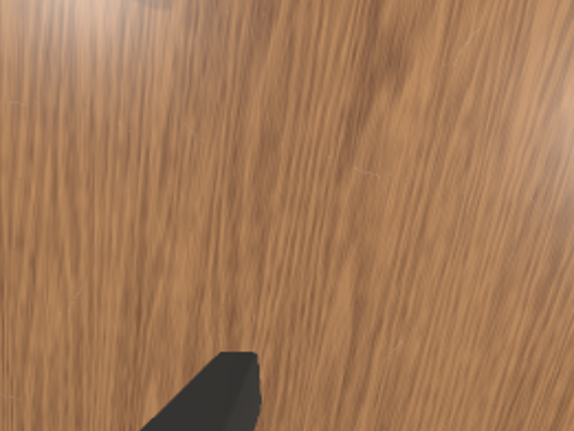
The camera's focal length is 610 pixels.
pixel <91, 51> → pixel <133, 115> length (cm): 4
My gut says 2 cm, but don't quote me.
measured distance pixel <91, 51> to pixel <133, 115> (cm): 4
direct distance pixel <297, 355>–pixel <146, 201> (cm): 13
